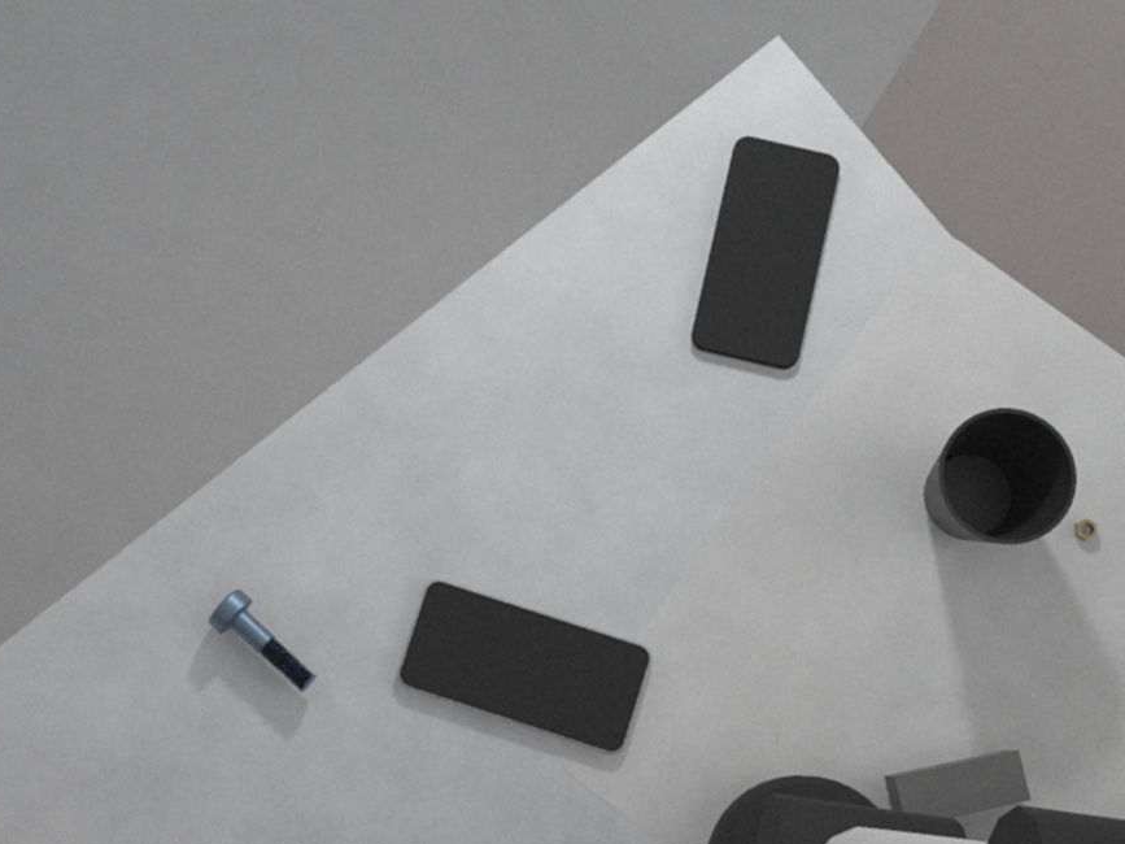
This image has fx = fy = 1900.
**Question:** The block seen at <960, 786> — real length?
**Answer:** 9 cm or so.

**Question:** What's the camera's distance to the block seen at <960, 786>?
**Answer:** Approximately 122 cm.

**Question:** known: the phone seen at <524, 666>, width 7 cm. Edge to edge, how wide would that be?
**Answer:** 7 cm wide.

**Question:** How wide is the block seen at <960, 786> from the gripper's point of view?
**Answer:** 3 cm wide.

